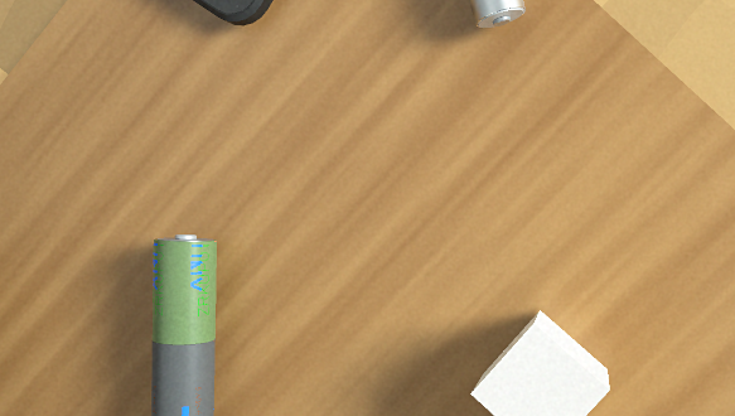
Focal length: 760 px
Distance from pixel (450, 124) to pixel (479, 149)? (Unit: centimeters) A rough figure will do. 1 centimetre
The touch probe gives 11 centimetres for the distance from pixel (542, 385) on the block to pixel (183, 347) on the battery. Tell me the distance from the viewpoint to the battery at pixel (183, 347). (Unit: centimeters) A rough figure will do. 24 centimetres
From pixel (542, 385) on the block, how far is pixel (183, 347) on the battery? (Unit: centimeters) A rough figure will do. 11 centimetres
